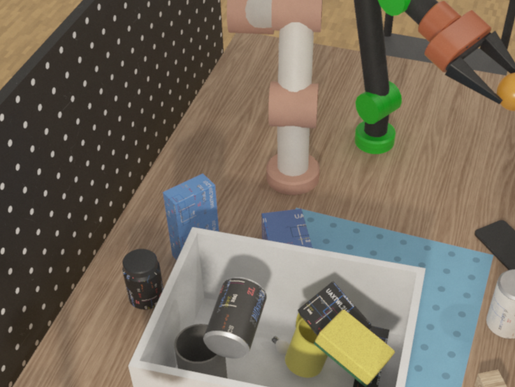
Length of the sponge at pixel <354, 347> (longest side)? 0.11 m.
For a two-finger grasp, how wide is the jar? 0.06 m.
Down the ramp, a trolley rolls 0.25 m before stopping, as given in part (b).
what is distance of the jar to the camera 1.41 m.
